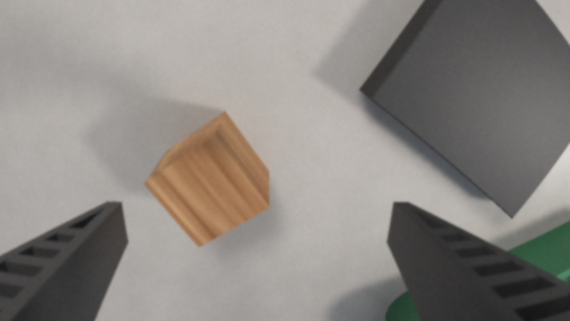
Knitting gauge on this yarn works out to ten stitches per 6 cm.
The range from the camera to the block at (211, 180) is 15 cm.
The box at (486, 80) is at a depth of 16 cm.
